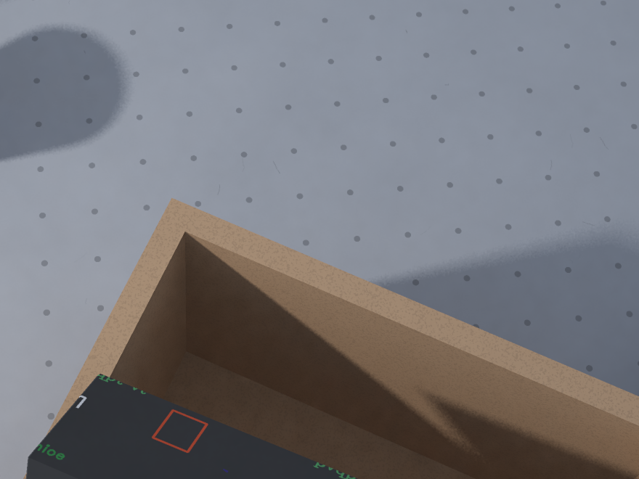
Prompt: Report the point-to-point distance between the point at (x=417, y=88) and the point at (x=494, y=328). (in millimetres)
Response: Roughly 164 millimeters

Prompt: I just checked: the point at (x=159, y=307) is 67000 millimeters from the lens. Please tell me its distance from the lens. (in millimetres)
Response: That 67000 millimeters doesn't fit this picture. I'd estimate 608 millimeters.

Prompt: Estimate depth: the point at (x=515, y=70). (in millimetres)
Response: Roughly 843 millimeters

